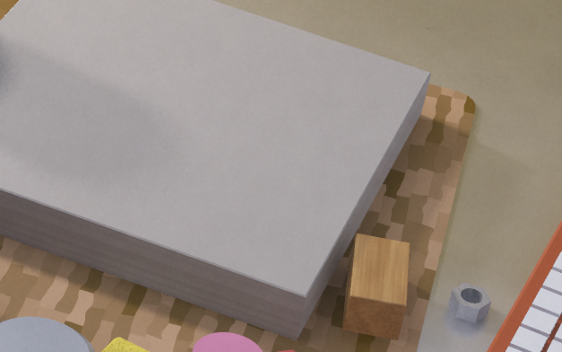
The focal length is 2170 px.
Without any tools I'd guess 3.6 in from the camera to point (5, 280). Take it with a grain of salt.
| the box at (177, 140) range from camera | 47.4 in |
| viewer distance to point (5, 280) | 44.6 in |
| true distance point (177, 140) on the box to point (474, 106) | 8.7 in |
